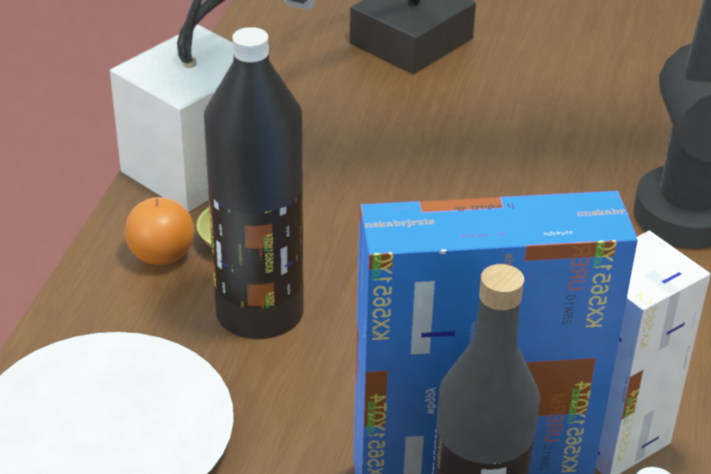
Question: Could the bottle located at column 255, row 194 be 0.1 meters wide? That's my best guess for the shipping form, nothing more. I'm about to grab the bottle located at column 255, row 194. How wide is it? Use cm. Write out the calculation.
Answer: Depth ≈ 132.2 cm
Endpoints: (208, 184), (301, 182)
Size in the image = √((301 - 208)² + (184 - 182)²) = 93 px
Focal length ≈ 1460 px
Real size = depth · size in the image / focal length = 132.2 · 93 / 1460 = 8.4 cm
